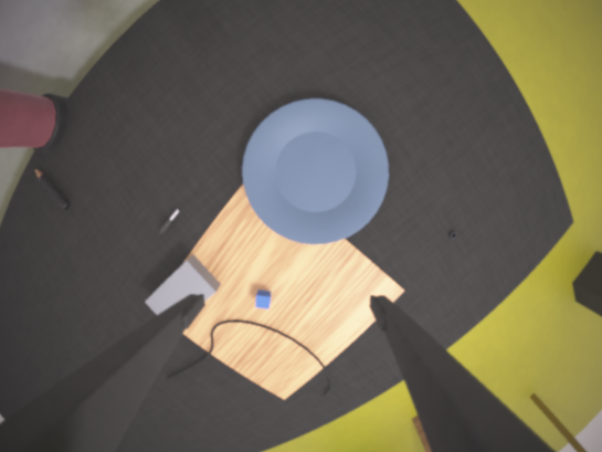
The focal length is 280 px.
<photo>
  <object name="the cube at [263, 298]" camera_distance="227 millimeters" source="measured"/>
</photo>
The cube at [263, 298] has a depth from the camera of 227 millimeters.
